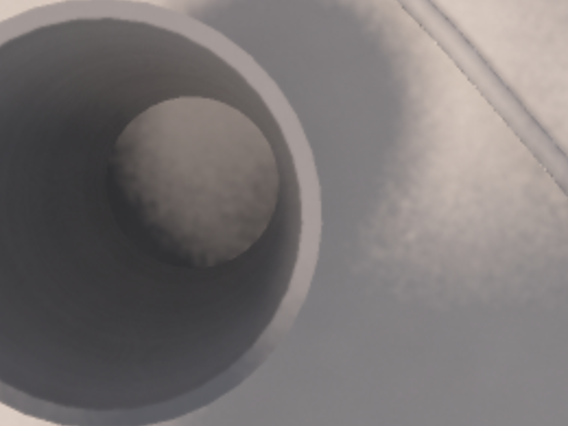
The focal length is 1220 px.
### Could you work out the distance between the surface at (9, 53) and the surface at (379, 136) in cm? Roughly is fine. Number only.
12

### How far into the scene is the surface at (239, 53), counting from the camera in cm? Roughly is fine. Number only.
19

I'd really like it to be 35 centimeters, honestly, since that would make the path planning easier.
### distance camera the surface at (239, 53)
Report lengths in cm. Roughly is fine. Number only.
19

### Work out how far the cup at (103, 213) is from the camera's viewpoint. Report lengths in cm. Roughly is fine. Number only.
28

